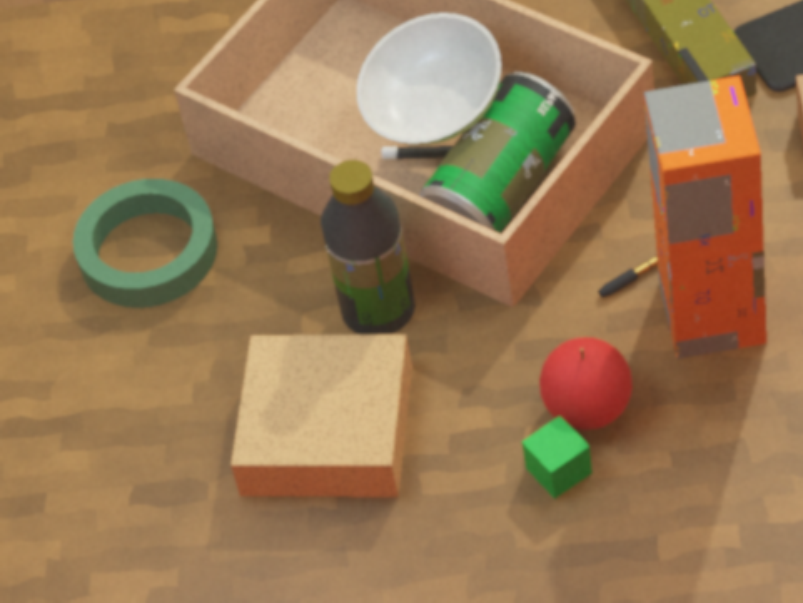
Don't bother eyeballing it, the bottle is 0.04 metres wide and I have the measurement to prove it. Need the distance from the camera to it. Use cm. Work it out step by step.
Real span ≈ 4.0 cm (given)
Edge pixels: (327, 255), (402, 240)
Span in pixels = √((402 − 327)² + (255 − 240)²) = 76 px
Focal length ≈ 2800 px
Distance from the camera = focal length × real span / span in pixels = 2800 × 4.0 / 76 = 147.4 cm
